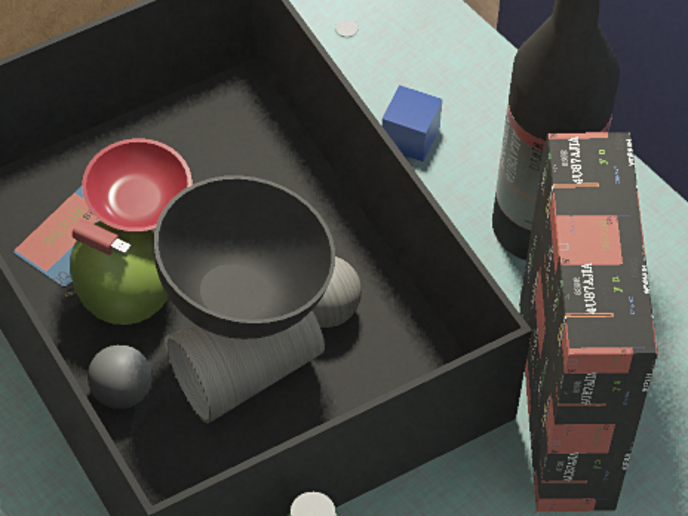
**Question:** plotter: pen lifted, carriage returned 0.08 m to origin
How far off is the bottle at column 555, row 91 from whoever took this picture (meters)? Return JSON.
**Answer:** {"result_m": 1.57}

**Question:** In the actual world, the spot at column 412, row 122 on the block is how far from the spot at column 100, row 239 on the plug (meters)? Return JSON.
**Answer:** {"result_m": 0.29}

